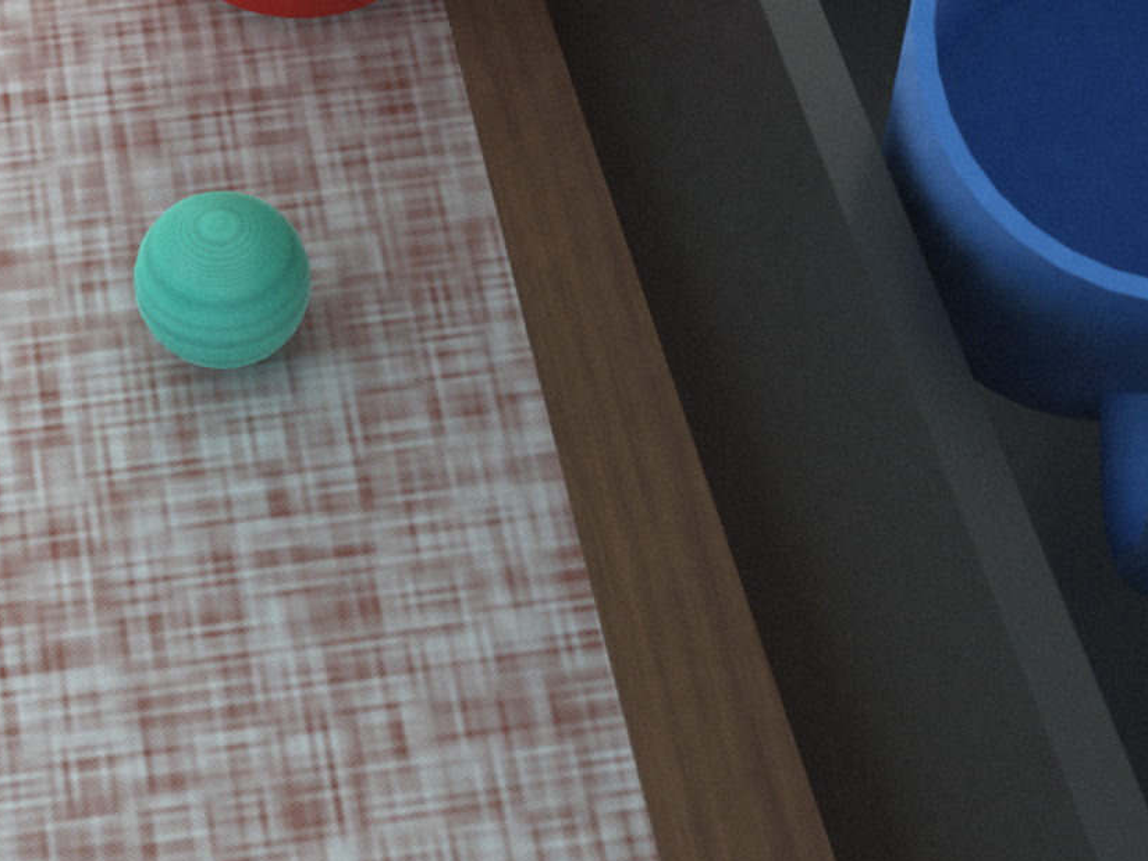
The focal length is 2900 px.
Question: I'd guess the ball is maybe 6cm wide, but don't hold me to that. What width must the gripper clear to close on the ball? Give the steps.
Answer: Depth: about 55.8 cm
Edges: (134, 279), (309, 279)
Apparent size = 309 - 134 = 175 px
True size = depth * apparent size / focal length = 55.8 * 175 / 2900 = 3.4 cm
